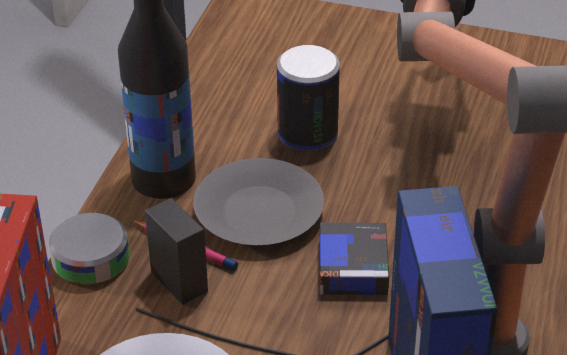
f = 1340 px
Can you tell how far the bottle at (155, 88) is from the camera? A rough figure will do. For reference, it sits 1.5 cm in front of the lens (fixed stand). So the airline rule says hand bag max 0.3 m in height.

Roughly 1.5 m. The 1.5 cm figure must have the wrong number or unit.

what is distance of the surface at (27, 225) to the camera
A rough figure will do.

1.2 m

